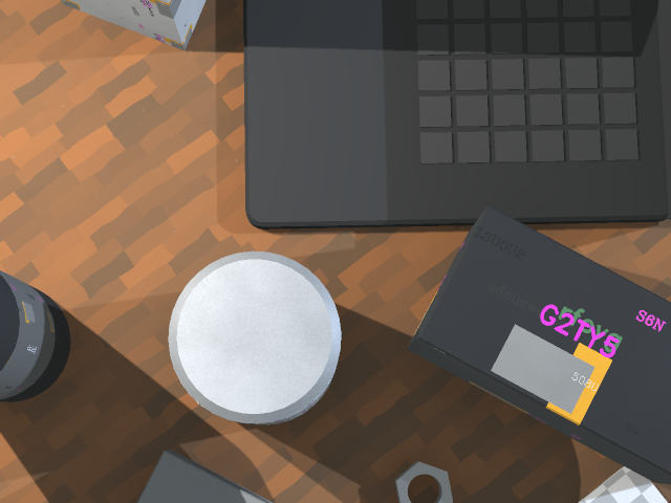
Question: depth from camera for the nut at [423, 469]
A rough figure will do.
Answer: 65 cm.

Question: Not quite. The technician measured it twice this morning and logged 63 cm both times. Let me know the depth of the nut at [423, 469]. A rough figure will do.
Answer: 63 cm.

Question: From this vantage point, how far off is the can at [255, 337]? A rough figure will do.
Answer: 54 cm.

